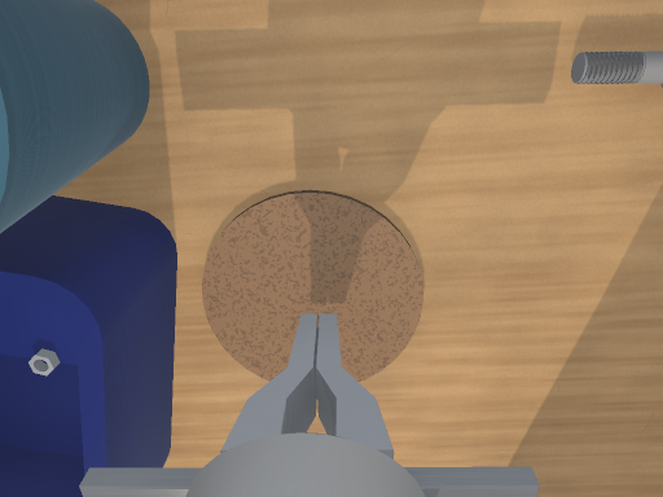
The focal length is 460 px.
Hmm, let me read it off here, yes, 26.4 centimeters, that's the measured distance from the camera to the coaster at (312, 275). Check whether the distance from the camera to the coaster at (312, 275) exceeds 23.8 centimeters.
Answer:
Yes
